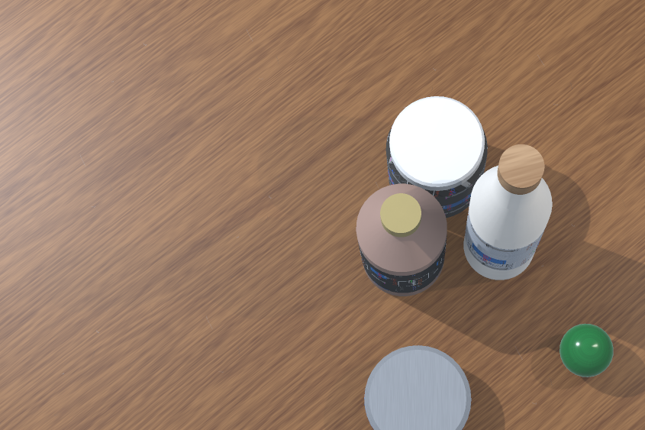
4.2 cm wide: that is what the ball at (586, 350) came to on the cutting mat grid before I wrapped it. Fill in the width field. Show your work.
True span ≈ 4.2 cm (given)
Answer: 4.2 cm
